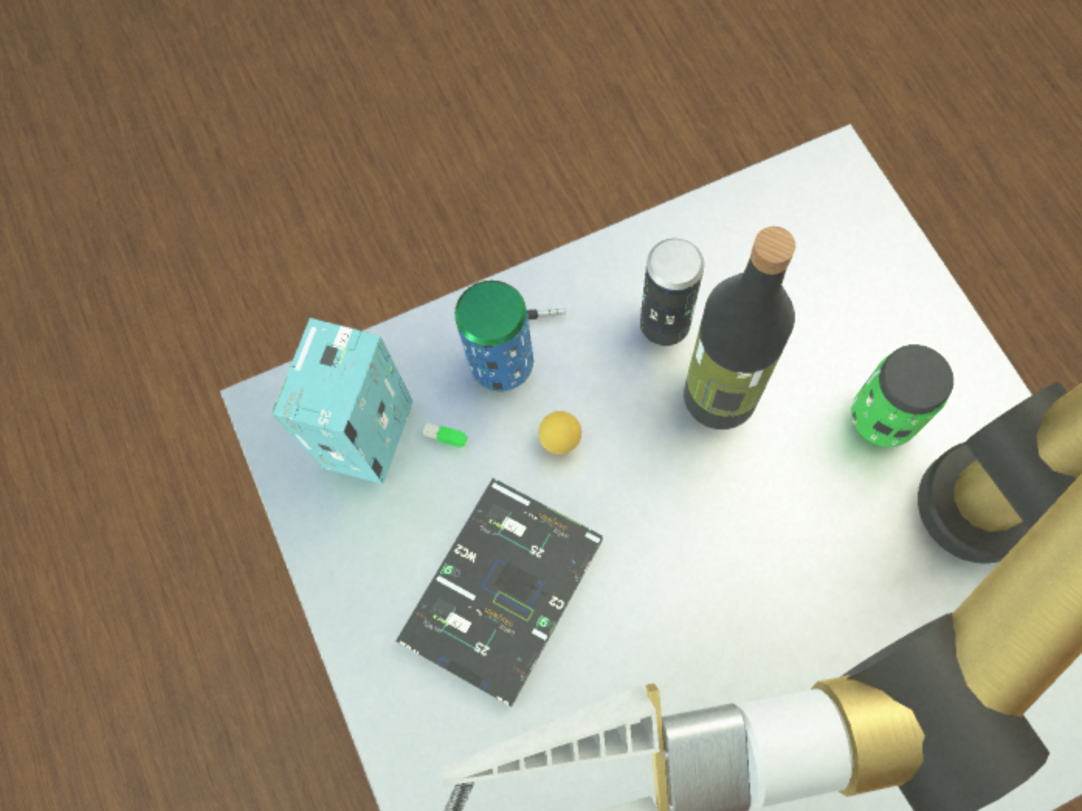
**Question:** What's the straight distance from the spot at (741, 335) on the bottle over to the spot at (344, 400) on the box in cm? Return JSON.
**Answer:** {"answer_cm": 33.3}

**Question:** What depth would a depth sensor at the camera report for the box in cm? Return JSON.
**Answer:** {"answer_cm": 79.8}

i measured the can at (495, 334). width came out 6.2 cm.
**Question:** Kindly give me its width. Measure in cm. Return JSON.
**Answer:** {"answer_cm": 6.2}

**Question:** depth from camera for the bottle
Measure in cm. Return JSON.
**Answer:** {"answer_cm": 76.8}

